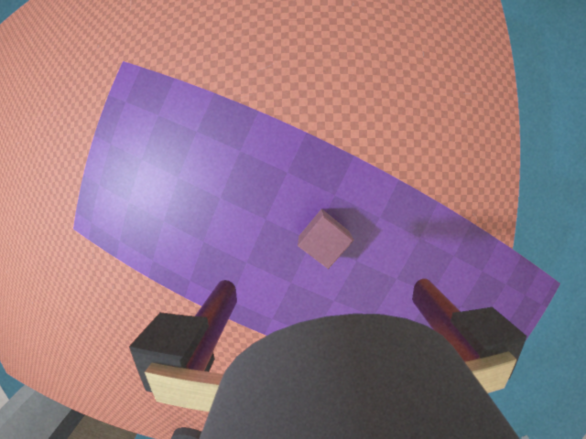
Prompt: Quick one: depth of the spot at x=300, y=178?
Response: The range from the camera to the spot at x=300, y=178 is 0.269 m.

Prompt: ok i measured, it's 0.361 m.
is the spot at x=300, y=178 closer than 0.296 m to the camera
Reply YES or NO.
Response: NO.

